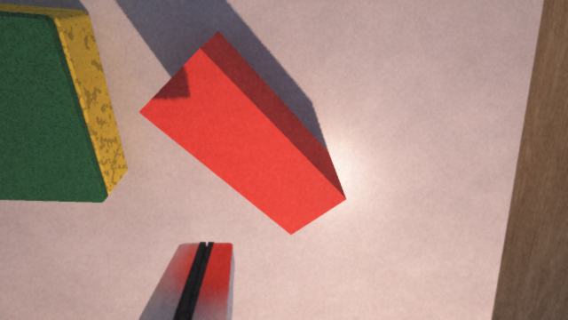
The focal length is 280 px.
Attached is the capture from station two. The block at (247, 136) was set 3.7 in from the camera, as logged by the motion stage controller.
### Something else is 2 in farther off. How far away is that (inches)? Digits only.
5.7

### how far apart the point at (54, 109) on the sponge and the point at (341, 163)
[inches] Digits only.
4.8

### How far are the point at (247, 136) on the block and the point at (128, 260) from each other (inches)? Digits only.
5.4

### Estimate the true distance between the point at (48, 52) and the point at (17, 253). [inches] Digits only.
5.8

